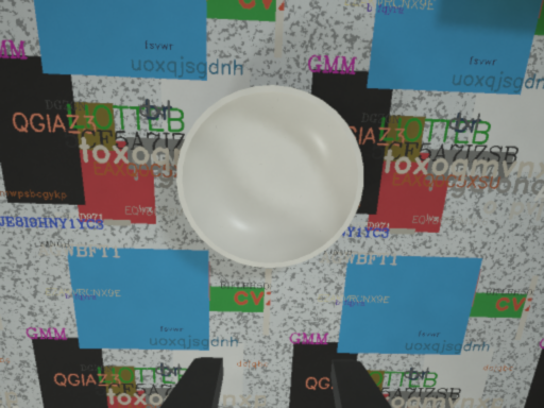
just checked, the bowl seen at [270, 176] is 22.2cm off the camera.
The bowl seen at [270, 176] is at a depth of 22.2cm.
